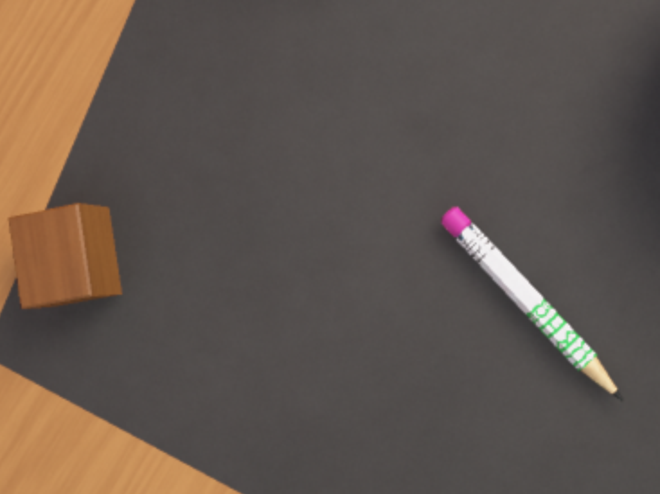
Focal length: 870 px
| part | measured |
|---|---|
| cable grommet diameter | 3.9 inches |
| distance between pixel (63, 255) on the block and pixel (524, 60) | 7 inches |
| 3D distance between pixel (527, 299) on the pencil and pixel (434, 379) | 1.7 inches |
